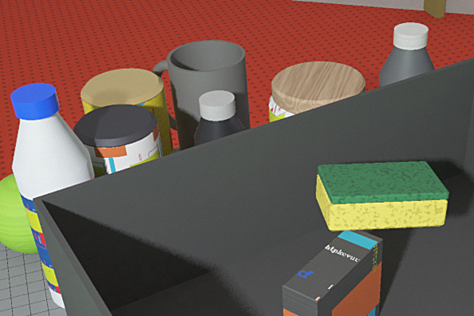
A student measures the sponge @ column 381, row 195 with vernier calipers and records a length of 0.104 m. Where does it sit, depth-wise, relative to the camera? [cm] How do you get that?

Real span: about 10.4 cm (your figure)
Edge pixels: (317, 198), (448, 193)
Span in pixels = sqrt((448 - 317)^2 + (198 - 193)^2) = 131 px
Focal length: about 750 px
Depth = focal length * real span / span in pixels = 750 * 10.4 / 131 = 59.5 cm
